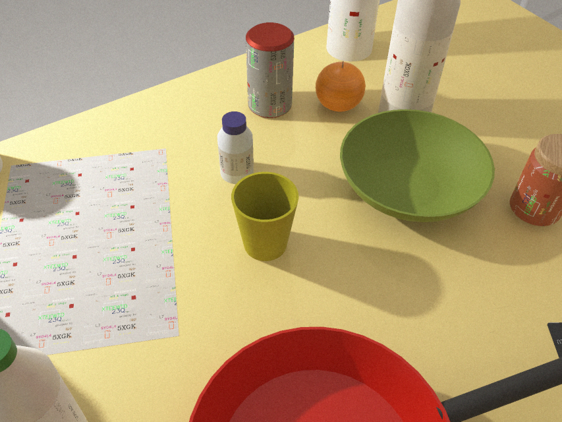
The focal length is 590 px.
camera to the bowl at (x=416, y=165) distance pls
80.4 centimetres.
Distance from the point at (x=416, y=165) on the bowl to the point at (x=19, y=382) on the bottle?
56.1 centimetres.
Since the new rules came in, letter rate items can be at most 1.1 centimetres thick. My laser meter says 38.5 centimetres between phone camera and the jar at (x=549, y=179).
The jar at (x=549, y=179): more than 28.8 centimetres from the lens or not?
Yes.
